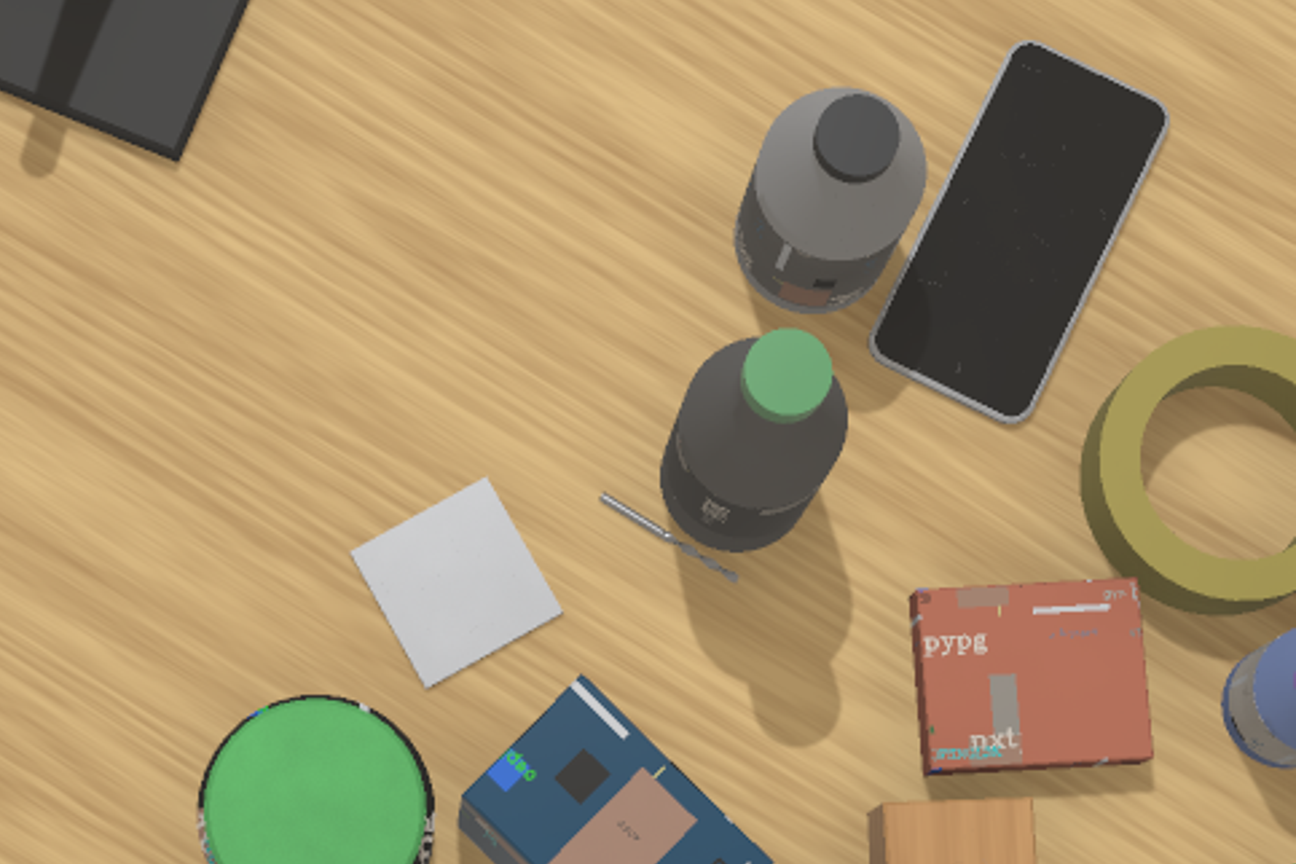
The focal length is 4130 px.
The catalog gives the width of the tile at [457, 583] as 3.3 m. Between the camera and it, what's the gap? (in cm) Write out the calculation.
3.3 m can't be right, so I'll go by the picture.
Physical size ≈ 6.0 cm
Edges: (390, 619), (523, 545)
Apparent size = √((523 - 390)² + (619 - 545)²) = 152 px
Distance from the camera = focal length · physical size / apparent size = 4130 · 6.0 / 152 = 163.0 cm
